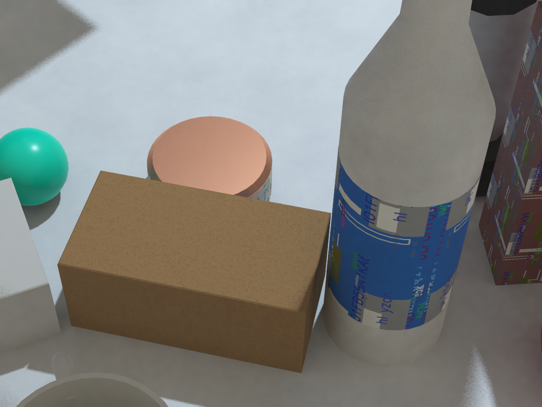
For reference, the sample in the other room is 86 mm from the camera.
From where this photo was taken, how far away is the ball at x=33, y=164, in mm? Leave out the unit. 671
